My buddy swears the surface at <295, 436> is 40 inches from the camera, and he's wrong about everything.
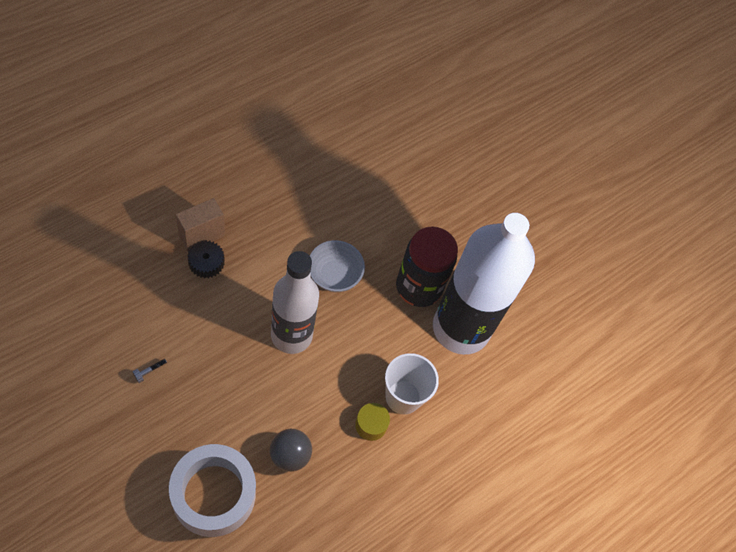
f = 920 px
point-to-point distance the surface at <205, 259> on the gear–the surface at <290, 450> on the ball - 13 inches.
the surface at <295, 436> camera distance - 47.2 inches.
